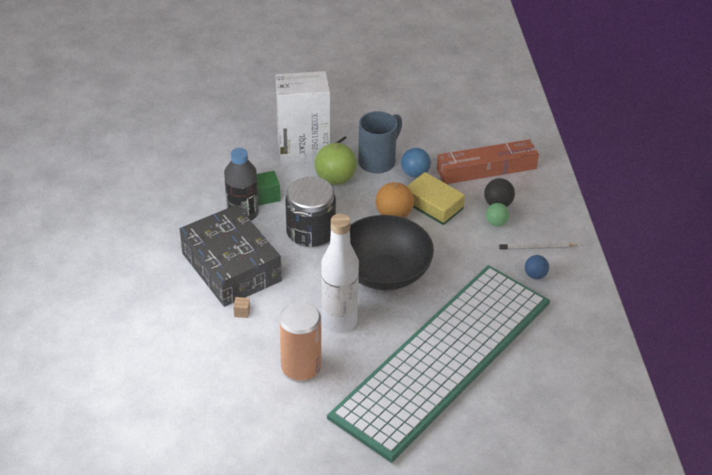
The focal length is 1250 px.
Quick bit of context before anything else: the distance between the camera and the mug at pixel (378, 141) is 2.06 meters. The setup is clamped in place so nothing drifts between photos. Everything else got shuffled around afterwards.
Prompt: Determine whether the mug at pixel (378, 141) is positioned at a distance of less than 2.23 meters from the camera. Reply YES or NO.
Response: YES

